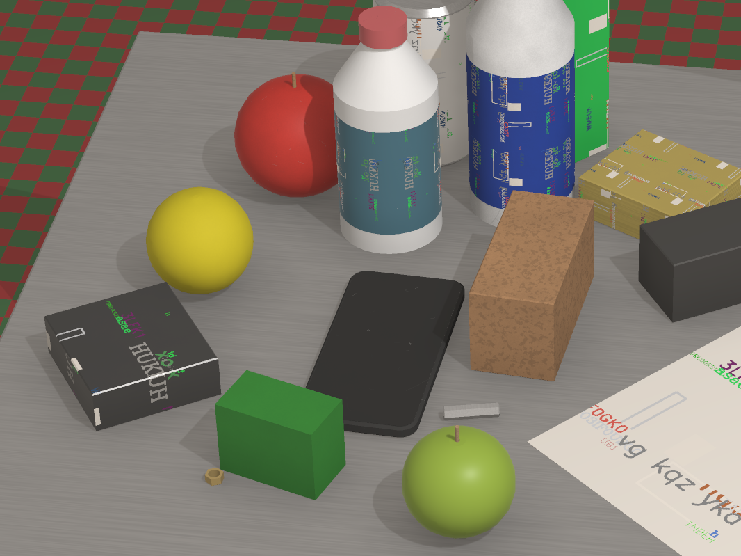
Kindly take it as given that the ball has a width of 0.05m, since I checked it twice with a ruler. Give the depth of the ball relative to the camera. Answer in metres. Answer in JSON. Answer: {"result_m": 1.49}
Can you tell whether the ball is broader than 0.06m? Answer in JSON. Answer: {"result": false}
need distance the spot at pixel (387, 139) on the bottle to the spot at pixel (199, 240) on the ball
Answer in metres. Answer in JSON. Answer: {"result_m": 0.1}
